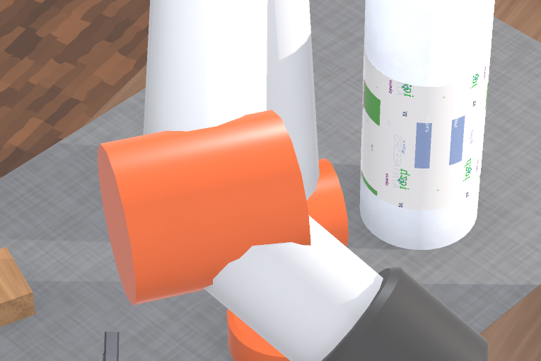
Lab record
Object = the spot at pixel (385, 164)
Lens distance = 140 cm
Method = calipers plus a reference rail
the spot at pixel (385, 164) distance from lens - 140 cm
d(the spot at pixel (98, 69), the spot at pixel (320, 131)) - 121 cm
